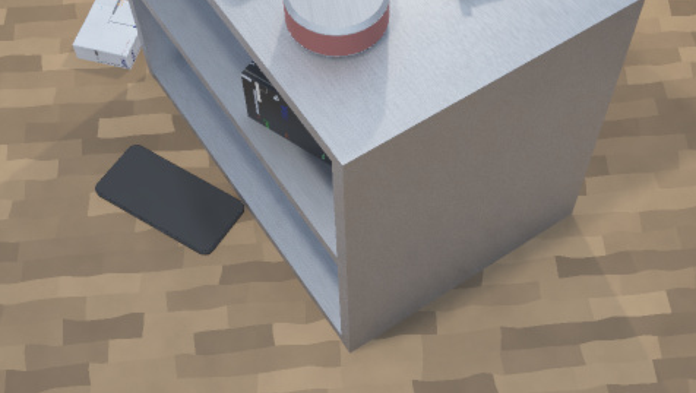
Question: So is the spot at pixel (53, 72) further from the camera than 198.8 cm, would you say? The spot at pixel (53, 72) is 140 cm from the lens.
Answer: No

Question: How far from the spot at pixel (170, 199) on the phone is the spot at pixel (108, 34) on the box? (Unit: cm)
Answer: About 25.9 cm

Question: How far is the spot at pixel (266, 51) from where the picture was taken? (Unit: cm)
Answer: About 90.7 cm

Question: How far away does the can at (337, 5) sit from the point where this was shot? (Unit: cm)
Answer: About 88.4 cm

